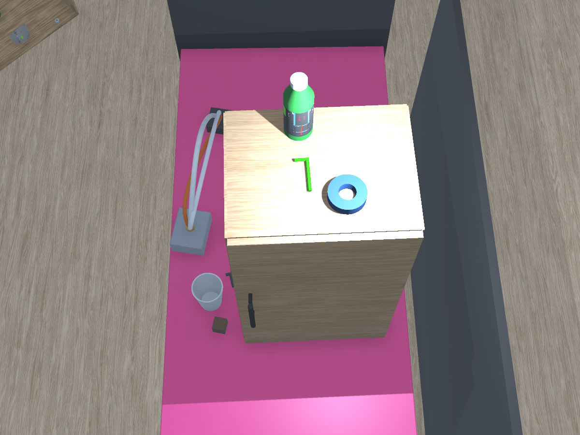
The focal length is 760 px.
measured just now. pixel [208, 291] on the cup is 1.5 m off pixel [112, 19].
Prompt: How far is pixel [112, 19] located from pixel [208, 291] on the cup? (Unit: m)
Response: 1.5 m

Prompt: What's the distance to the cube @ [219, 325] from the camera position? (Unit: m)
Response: 1.66 m

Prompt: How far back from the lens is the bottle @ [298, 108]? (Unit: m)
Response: 1.17 m

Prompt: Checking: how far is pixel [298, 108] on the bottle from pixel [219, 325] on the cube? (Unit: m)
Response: 0.65 m

